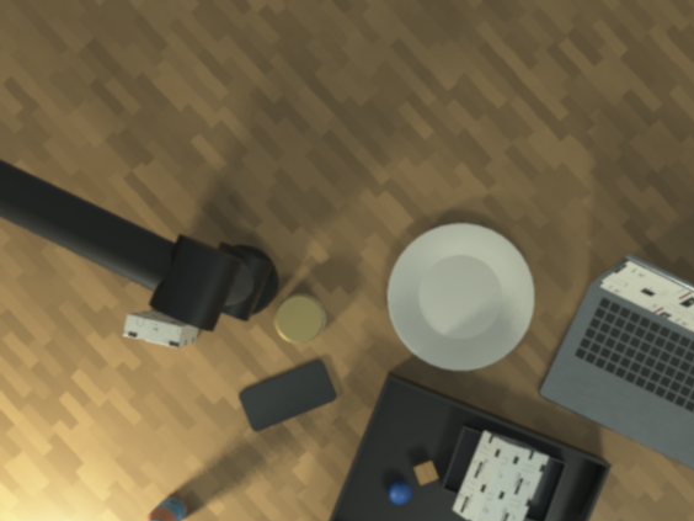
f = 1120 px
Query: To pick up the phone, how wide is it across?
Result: About 0.07 m
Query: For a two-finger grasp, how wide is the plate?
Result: About 0.25 m
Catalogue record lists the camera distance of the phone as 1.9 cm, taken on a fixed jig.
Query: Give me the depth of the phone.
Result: That 1.9 cm doesn't fit this picture. I'd estimate 1.91 m.
